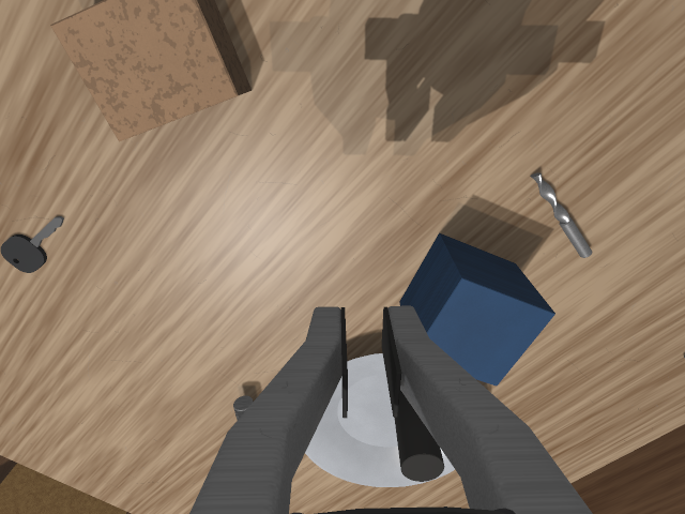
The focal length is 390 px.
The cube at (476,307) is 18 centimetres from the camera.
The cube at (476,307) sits 18 centimetres from the camera.
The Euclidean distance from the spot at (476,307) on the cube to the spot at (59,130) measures 22.1 centimetres.
